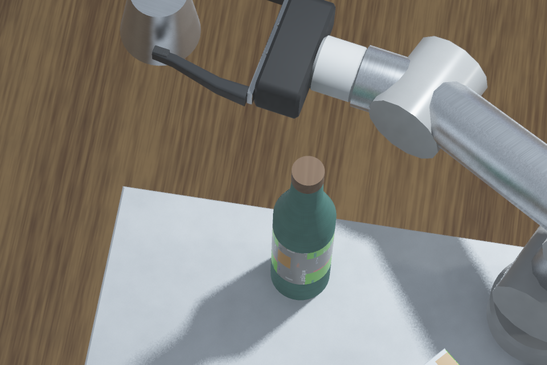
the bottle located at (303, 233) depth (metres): 1.83
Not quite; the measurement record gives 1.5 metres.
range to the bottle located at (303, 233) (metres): 1.5
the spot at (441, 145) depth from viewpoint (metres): 1.54
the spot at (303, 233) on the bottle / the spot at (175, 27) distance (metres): 0.21
